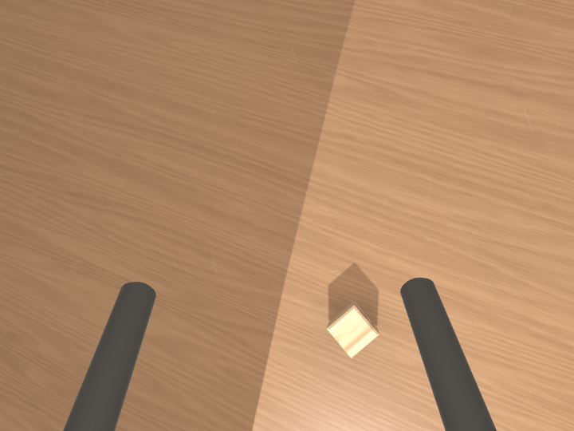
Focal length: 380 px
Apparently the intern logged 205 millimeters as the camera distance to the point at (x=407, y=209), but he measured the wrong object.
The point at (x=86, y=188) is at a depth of 305 millimeters.
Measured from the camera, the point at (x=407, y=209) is 261 millimeters away.
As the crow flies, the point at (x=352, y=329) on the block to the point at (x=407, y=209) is 89 millimeters.
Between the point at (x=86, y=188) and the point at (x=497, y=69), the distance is 318 millimeters.
